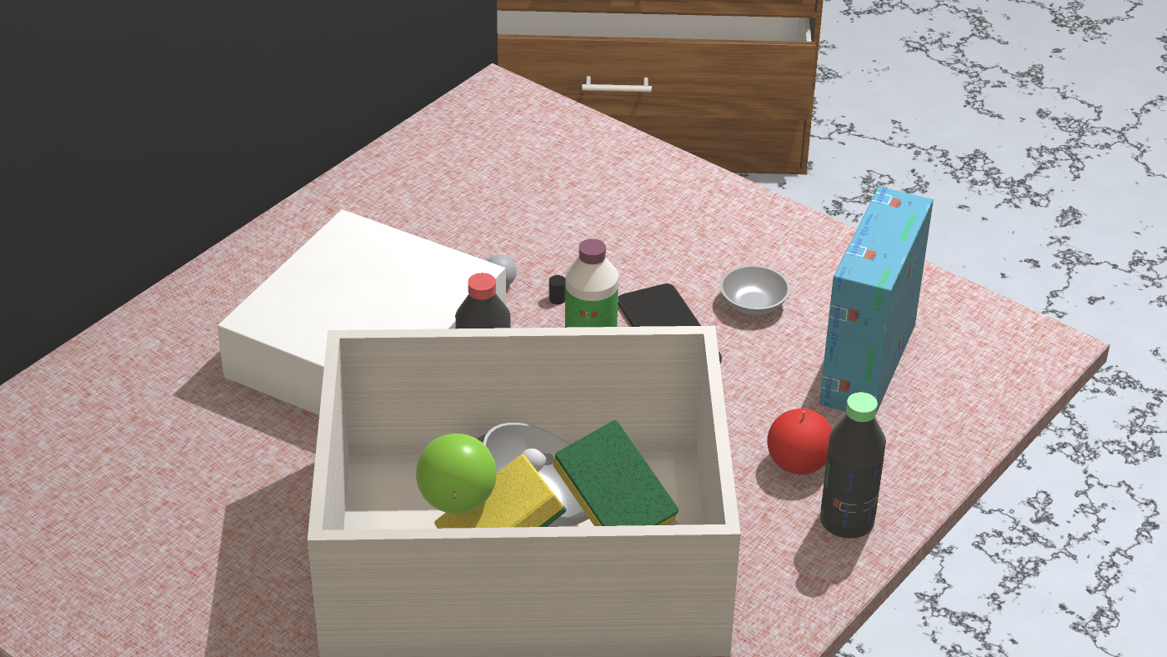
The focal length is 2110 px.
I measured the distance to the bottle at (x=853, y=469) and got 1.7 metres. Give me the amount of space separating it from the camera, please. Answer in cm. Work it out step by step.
Depth = 170.0 cm (your figure)
No estimate is needed, so the answer is 170.0 cm.
